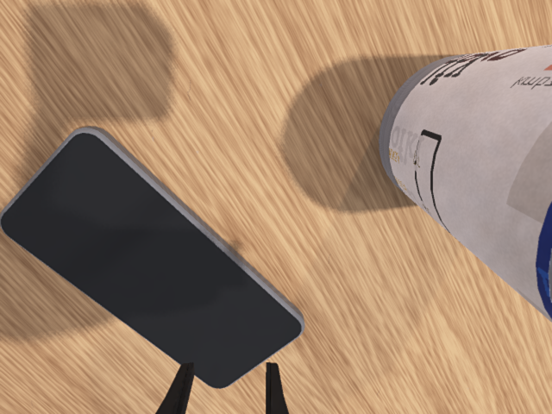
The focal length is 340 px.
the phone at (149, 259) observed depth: 16.9cm.
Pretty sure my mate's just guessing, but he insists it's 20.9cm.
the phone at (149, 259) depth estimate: 16.9cm.
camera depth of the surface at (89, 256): 16.8cm.
